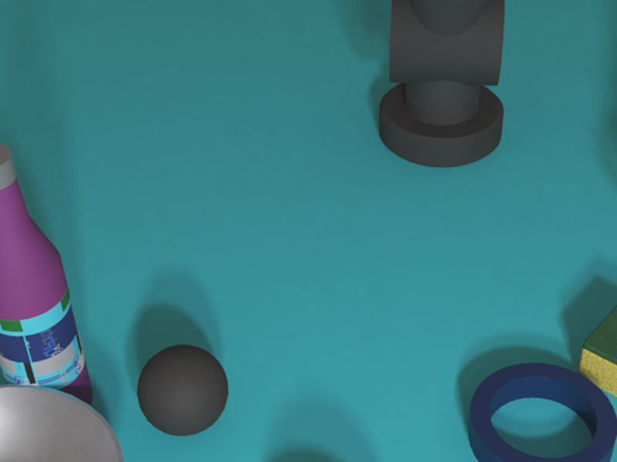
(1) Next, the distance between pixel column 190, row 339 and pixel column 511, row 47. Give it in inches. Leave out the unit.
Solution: 22.2
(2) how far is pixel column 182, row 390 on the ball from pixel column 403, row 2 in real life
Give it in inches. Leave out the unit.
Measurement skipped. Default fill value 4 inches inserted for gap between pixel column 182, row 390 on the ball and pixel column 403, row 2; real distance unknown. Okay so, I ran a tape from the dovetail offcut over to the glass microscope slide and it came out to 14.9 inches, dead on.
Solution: 17
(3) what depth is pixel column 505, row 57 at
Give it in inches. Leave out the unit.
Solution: 47
